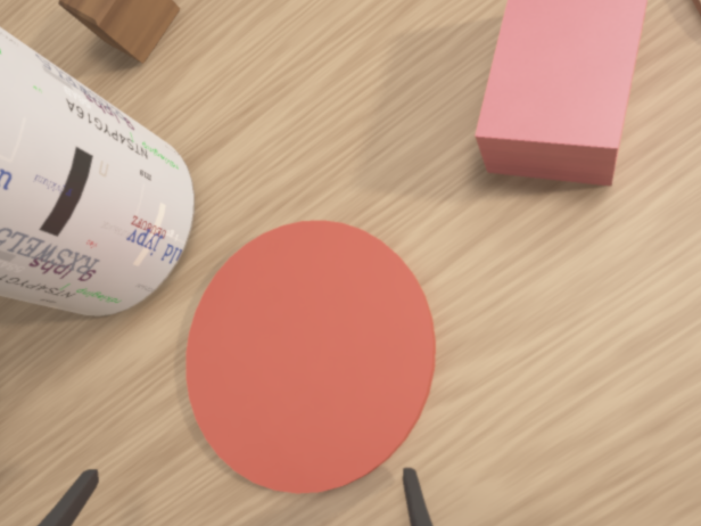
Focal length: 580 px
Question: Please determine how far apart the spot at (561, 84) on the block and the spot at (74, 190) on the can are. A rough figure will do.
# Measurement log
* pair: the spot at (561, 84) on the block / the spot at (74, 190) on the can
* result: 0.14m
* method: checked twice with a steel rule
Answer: 0.14m

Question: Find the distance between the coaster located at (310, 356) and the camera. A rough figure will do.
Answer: around 0.19m

